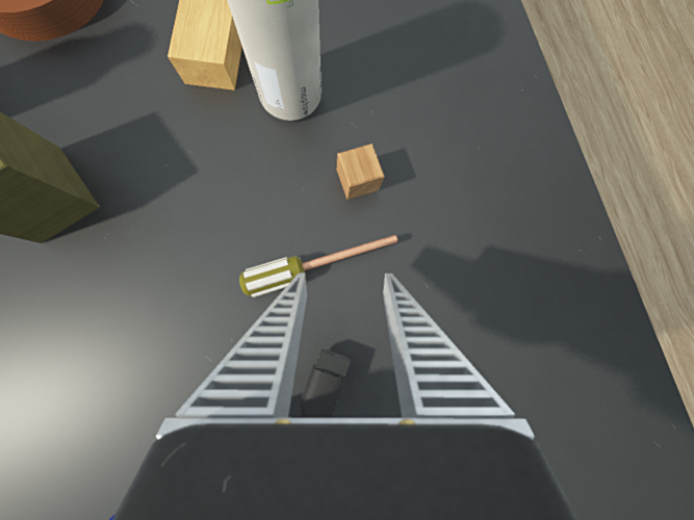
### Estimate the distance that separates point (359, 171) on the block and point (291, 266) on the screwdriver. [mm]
87 millimeters

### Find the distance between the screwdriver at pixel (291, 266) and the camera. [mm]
212 millimeters

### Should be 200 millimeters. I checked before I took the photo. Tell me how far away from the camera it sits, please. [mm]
200 millimeters

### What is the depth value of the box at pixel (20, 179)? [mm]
164 millimeters

